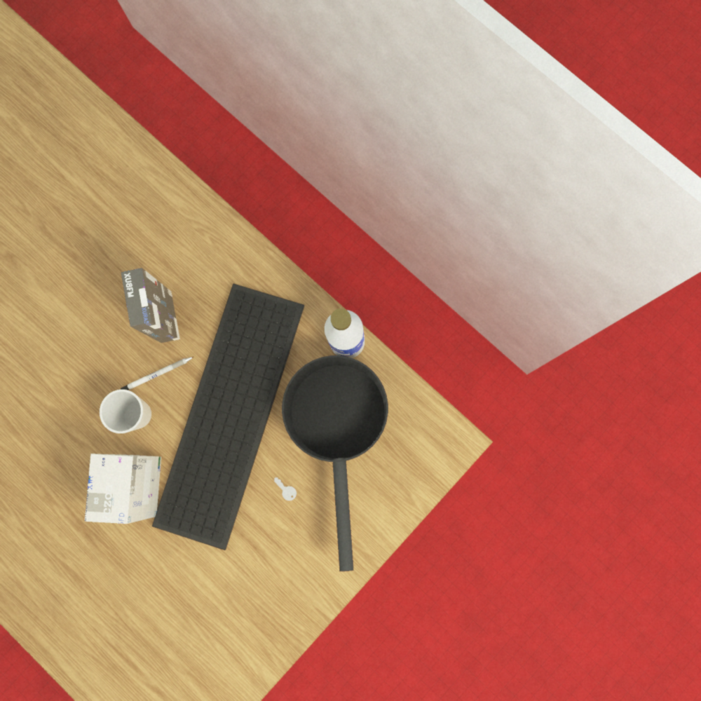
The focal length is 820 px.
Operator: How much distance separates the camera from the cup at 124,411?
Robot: roughly 1.41 m
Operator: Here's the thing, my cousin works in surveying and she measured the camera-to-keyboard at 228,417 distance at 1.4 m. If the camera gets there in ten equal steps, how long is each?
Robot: 0.14 m
